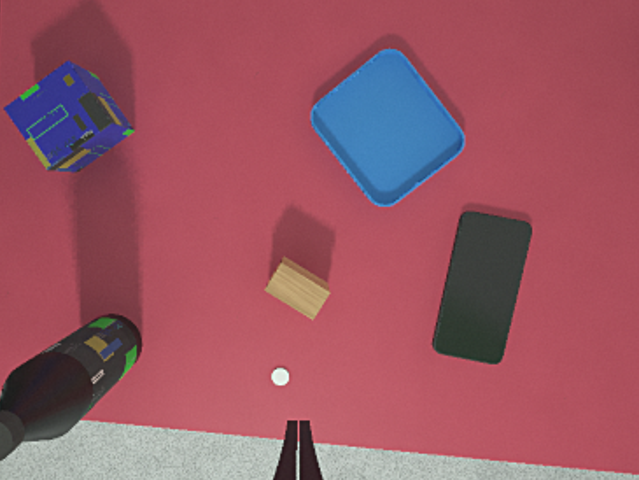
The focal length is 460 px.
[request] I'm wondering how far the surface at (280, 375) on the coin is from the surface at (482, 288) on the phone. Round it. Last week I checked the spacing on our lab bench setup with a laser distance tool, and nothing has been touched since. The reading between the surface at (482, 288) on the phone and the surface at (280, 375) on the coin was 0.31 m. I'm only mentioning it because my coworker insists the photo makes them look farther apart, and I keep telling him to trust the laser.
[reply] 0.31 m
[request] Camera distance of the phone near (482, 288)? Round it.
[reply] about 0.66 m
